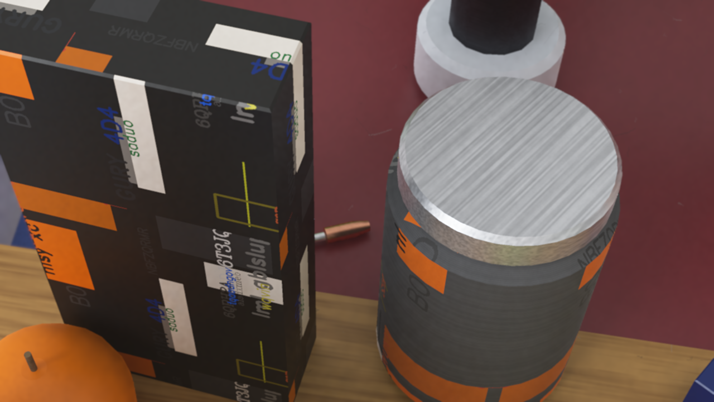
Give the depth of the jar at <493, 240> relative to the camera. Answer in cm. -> 32.6 cm
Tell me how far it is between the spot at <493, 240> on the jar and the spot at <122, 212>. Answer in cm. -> 12.1 cm
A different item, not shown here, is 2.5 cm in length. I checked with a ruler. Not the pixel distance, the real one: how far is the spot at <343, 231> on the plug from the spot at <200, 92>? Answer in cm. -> 19.6 cm
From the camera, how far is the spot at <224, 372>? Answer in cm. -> 40.7 cm
